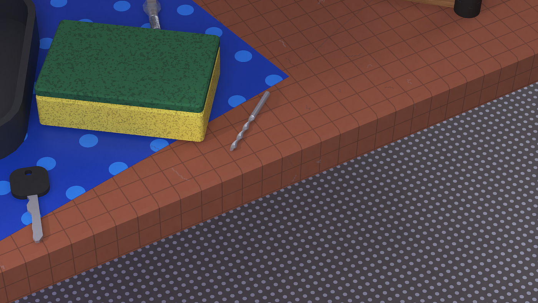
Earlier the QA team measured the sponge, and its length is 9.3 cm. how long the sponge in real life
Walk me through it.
Real size ≈ 9.3 cm (given)
Answer: 9.3 cm
